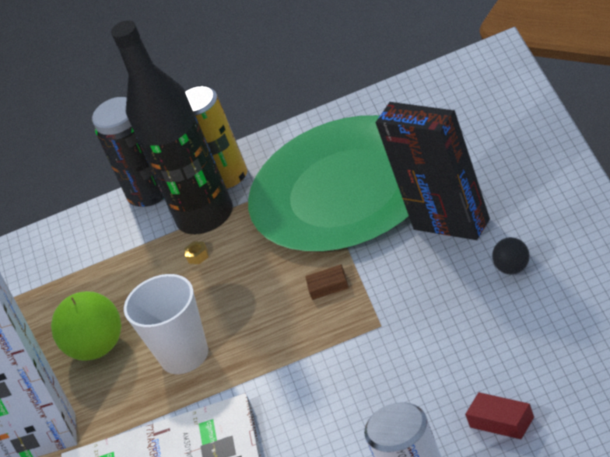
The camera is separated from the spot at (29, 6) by 4.8 meters.
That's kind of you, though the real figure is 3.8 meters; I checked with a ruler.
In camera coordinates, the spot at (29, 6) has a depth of 3.8 meters.
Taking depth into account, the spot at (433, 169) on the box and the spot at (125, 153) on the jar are 0.3 meters apart.
